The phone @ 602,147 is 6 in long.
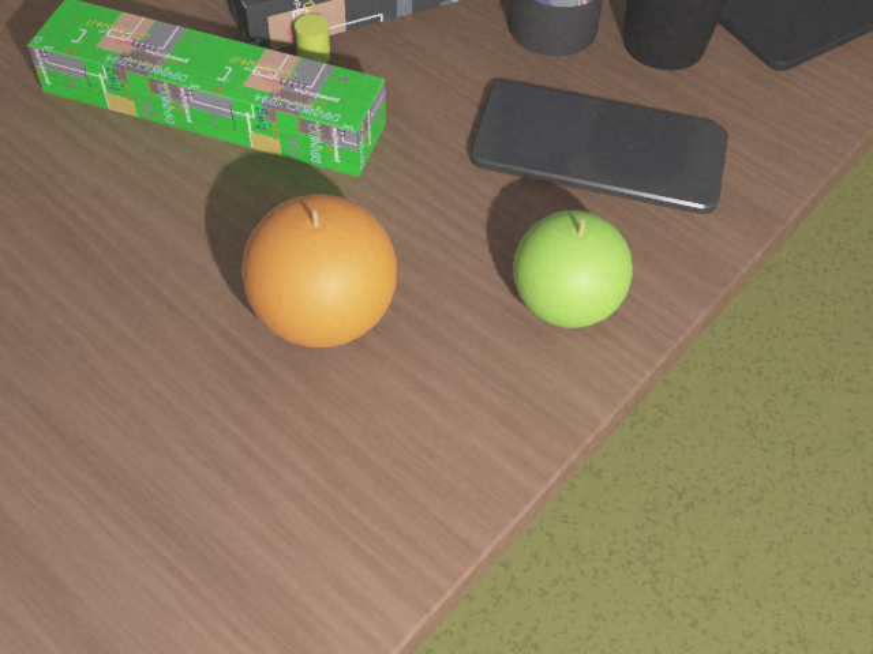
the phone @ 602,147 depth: 27 in
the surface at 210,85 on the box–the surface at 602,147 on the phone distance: 9 in
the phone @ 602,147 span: 6 in
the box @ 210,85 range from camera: 26 in
